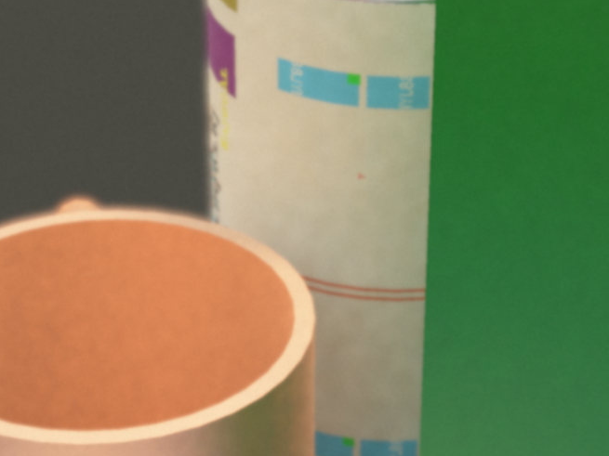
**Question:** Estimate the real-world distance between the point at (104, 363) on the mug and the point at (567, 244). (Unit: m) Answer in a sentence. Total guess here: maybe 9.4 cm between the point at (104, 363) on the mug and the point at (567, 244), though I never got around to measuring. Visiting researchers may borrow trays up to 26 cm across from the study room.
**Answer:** It comes to 0.131 m.

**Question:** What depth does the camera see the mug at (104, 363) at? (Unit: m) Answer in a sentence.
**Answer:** The camera is 0.375 m from the mug at (104, 363).

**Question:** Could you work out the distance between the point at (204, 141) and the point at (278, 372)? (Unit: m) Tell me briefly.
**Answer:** Looks like 2.148 m.

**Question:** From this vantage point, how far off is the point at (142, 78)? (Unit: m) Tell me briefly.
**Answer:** Depth: 2.601 m.

